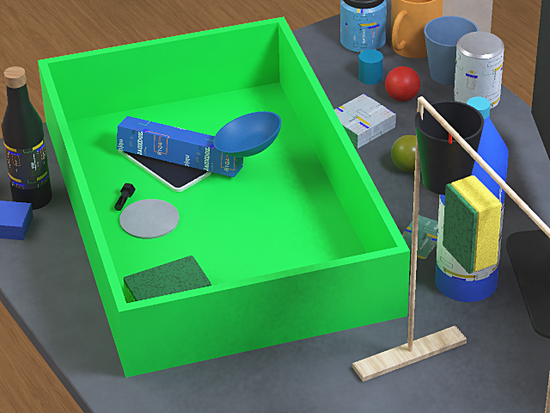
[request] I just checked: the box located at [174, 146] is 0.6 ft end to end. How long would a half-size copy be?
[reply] 0.3 ft
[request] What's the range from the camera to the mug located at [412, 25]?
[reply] ~8.4 ft
